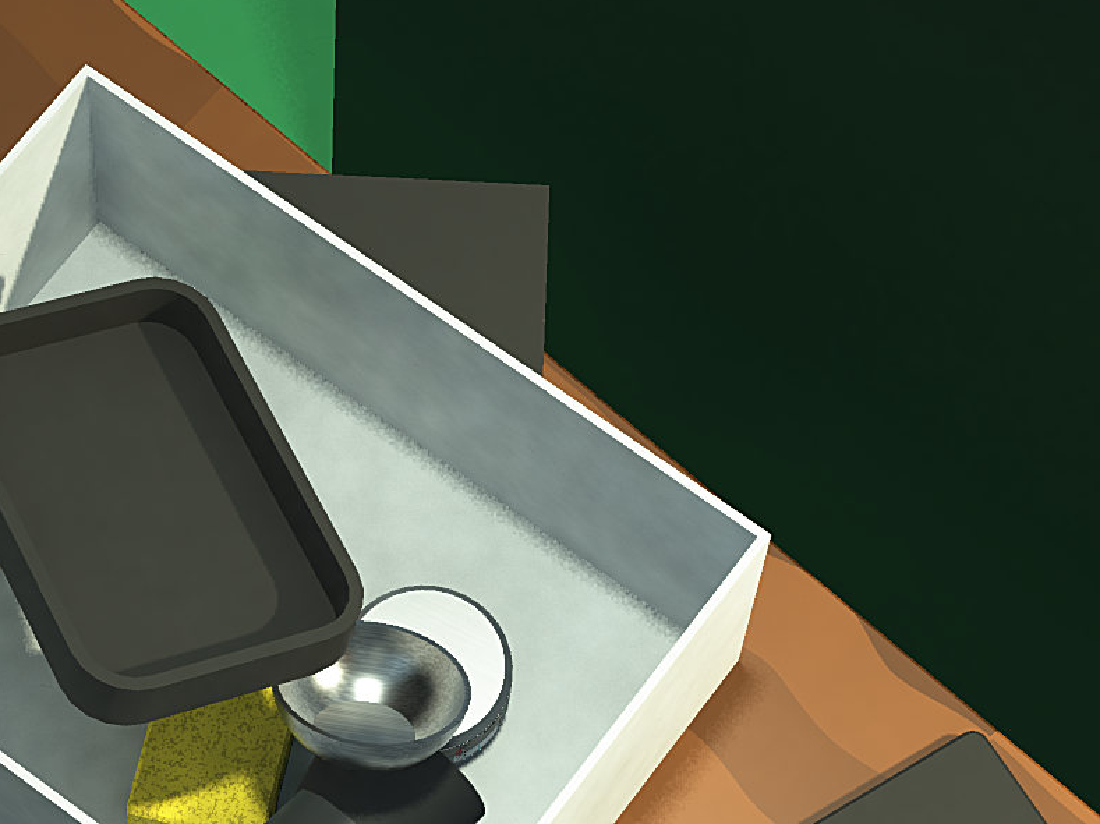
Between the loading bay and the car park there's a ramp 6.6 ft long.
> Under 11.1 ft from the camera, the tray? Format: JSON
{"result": true}
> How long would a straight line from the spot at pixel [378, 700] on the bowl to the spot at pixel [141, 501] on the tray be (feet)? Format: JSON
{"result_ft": 0.5}
